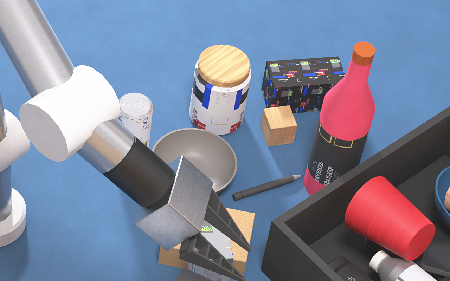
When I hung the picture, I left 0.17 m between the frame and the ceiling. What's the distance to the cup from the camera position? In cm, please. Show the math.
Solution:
Physical size ≈ 7.7 cm
Edges: (378, 244), (404, 196)
Apparent size = √((404 − 378)² + (244 − 196)²) = 55 px
Focal length ≈ 1350 px
Depth = focal length × physical size ÷ apparent size = 1350 × 7.7 ÷ 55 = 189.0 cm
